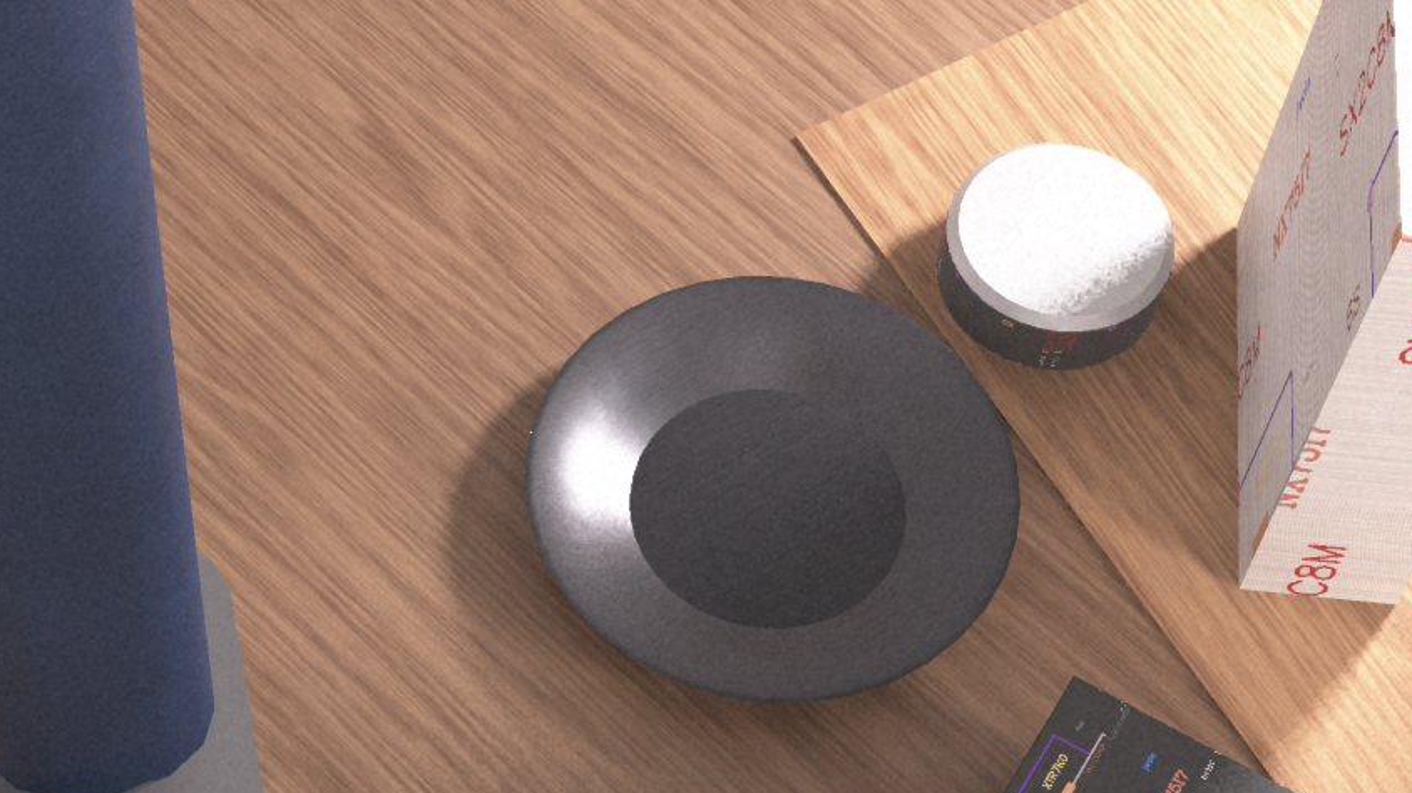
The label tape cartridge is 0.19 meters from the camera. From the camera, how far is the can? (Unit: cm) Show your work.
Physical size ≈ 8.3 cm
Opposite edges: (945, 220), (1161, 292)
Size in pixels = √((1161 − 945)² + (292 − 220)²) = 228 px
Focal length ≈ 3400 px
Distance = focal length × physical size ÷ size in pixels = 3400 × 8.3 ÷ 228 = 123.8 cm
